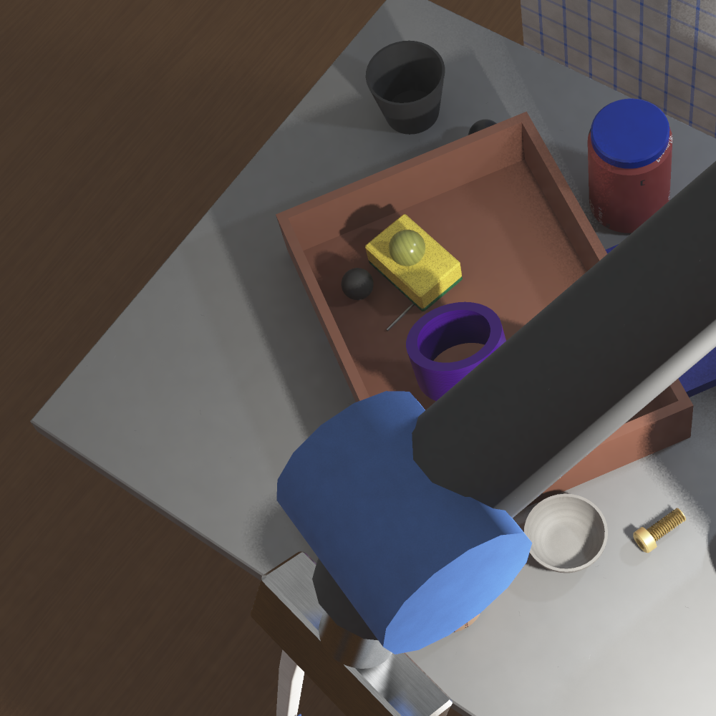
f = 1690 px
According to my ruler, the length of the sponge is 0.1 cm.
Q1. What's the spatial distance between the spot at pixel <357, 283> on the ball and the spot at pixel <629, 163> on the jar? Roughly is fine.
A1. 0.3 m.

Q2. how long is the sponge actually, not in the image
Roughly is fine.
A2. 0.1 cm can't be right. It looks like about 0.1 m.

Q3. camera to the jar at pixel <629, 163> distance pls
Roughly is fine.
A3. 1.7 m.

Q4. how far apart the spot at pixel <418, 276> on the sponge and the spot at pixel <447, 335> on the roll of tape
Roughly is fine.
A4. 0.1 m.

